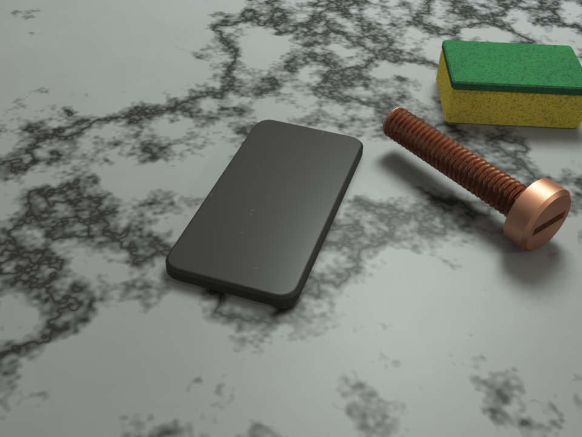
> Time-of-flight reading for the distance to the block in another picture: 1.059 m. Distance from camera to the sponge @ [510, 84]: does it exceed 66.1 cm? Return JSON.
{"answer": false}
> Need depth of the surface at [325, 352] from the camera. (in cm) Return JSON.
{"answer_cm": 33.9}
